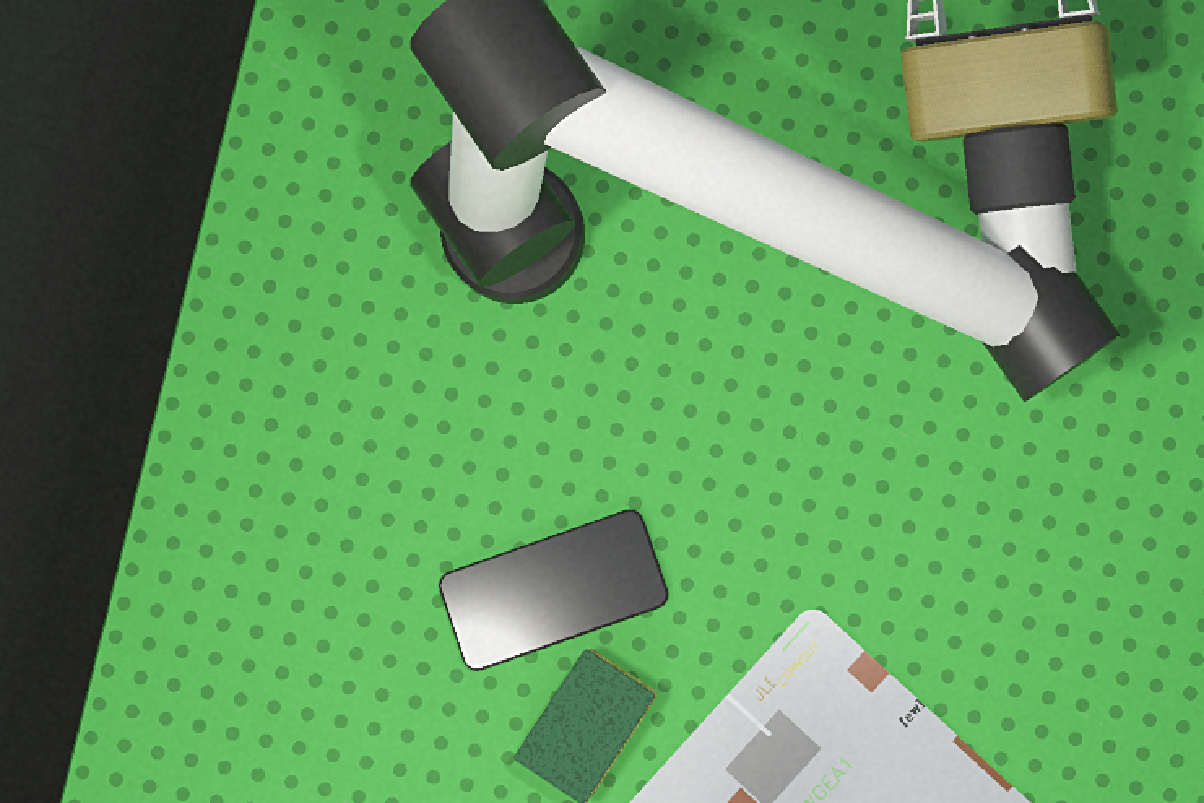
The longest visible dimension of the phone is 0.5 feet.
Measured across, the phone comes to 0.2 feet.
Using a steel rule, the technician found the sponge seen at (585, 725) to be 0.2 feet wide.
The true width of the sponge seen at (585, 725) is 0.2 feet.
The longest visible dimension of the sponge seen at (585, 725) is 0.3 feet.
